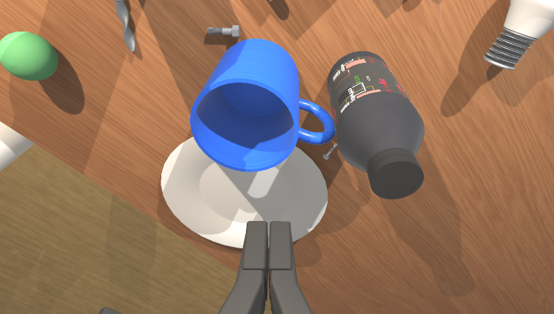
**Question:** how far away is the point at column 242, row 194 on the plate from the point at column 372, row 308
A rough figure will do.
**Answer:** ~37 centimeters

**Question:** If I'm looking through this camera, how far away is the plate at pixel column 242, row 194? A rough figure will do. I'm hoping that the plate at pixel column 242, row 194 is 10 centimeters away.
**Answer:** Close to 39 centimeters.

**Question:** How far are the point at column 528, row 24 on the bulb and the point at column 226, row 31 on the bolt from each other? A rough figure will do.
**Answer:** Roughly 23 centimeters.

